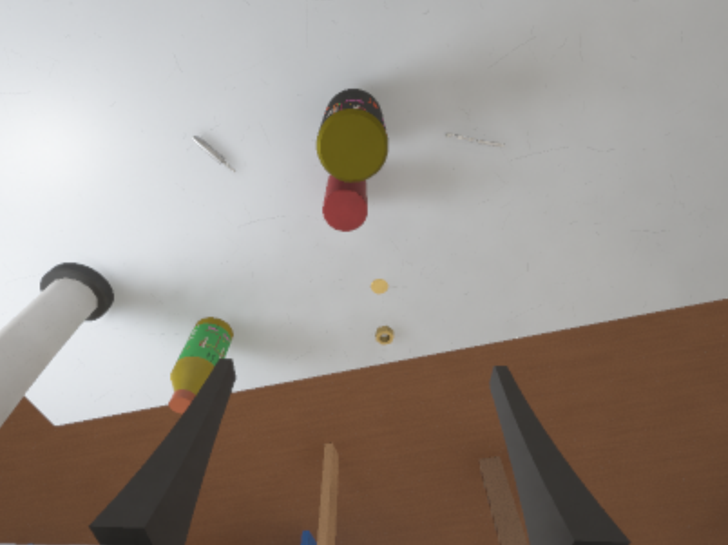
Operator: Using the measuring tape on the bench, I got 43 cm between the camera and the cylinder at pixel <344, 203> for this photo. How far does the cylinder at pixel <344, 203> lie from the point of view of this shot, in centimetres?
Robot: 43 cm
